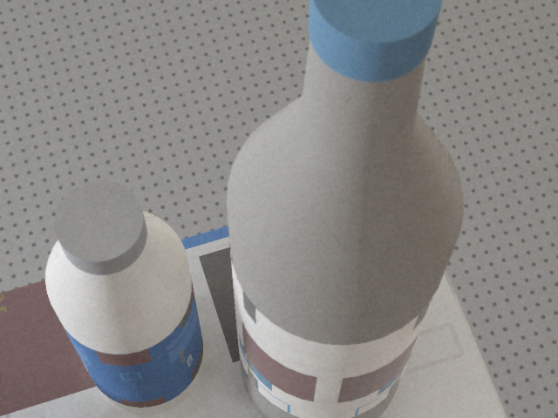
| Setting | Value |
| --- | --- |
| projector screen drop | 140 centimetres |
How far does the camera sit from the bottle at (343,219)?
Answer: ~31.4 centimetres.
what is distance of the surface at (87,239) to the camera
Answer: ~37.2 centimetres.
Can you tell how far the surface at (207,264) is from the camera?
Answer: ~54.5 centimetres.
